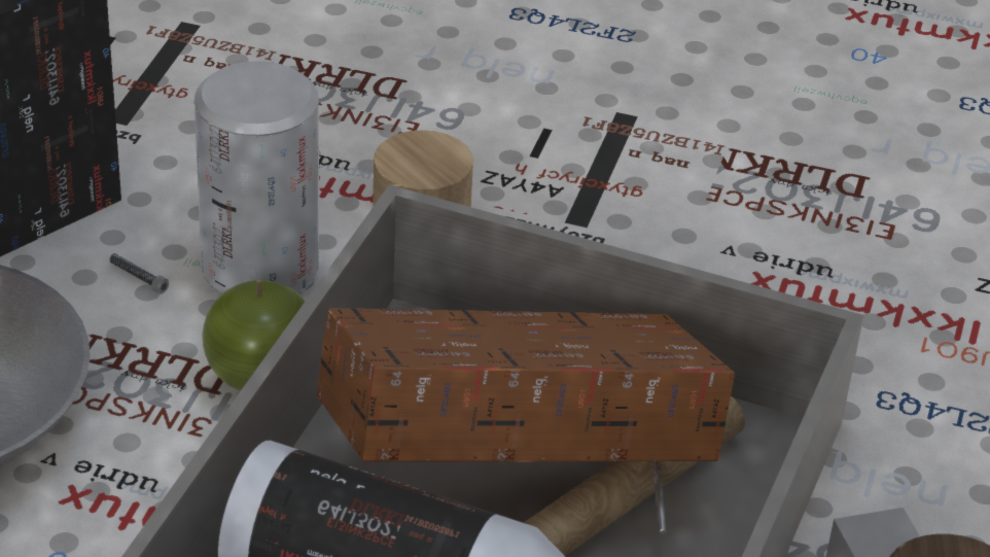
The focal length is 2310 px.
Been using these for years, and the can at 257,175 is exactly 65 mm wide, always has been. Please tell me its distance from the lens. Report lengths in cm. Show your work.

Actual size = 6.5 cm (your figure)
Edges: (198, 177), (318, 177)
Apparent size = 318 − 198 = 120 px
Distance = focal length × actual size ÷ apparent size = 2310 × 6.5 ÷ 120 = 125.1 cm
